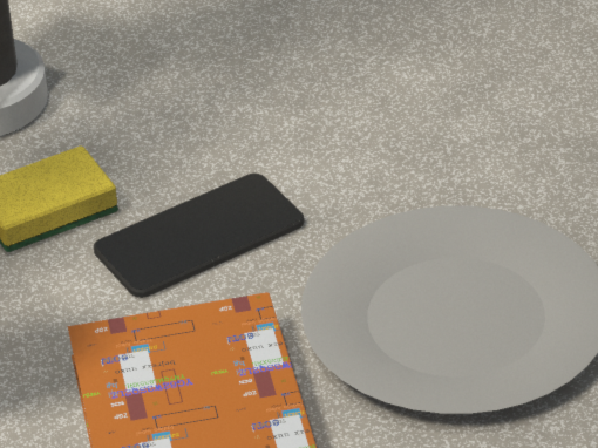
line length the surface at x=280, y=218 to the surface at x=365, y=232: 0.07 m
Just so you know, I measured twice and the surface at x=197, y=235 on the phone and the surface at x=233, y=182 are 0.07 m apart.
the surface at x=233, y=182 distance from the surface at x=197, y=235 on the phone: 0.07 m
